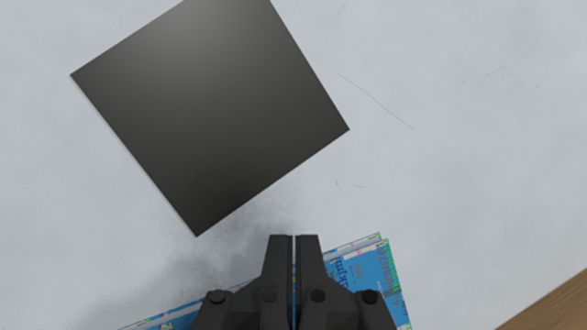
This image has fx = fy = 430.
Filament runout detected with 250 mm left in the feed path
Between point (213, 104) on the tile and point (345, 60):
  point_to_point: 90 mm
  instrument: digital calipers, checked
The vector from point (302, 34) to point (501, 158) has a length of 171 mm.
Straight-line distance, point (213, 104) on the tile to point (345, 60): 90 mm.
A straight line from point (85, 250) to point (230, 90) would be 134 mm long.
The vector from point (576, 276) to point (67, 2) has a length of 408 mm.
